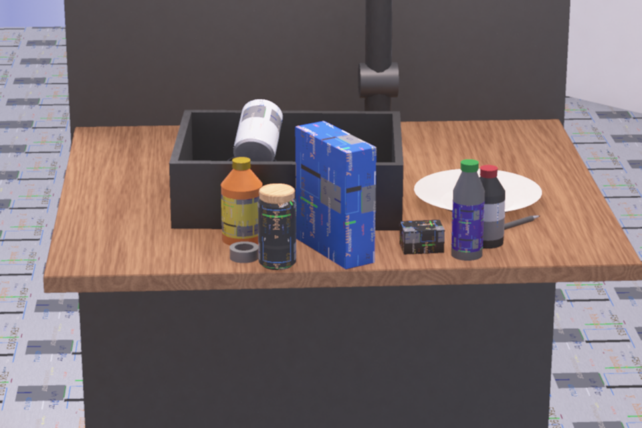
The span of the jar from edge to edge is 0.06 m.
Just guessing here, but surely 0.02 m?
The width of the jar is 0.06 m.
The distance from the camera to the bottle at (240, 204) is 3.06 m.
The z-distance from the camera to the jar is 2.96 m.
